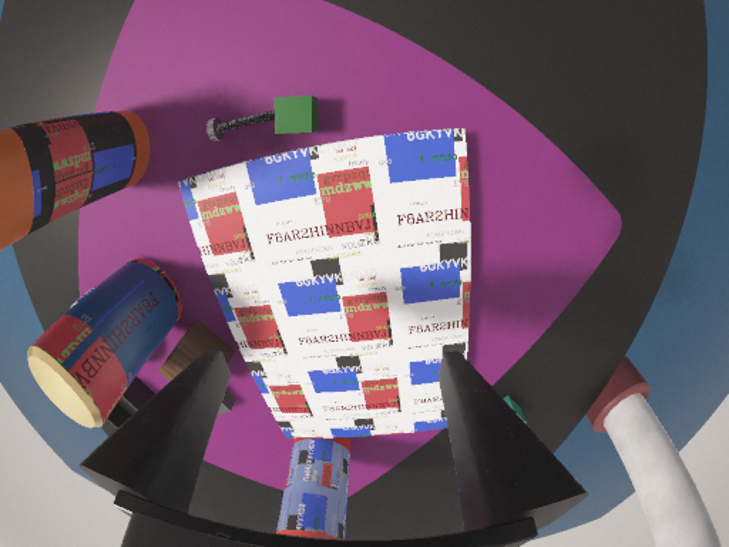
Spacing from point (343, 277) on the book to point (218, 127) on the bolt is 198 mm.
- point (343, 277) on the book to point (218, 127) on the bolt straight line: 198 mm
